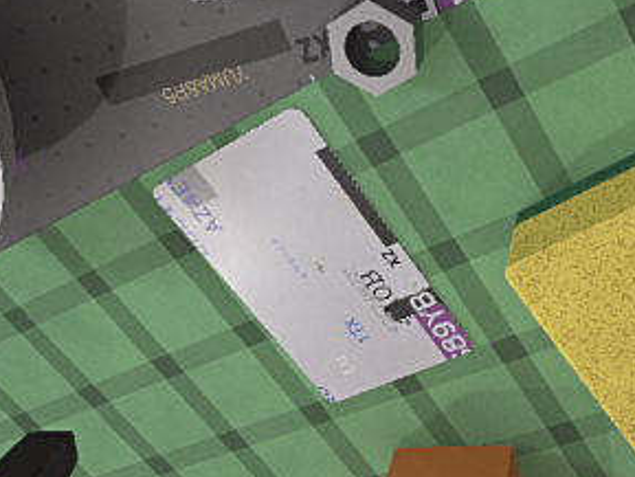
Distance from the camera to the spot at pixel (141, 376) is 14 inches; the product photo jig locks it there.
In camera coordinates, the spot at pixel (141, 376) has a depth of 14 inches.
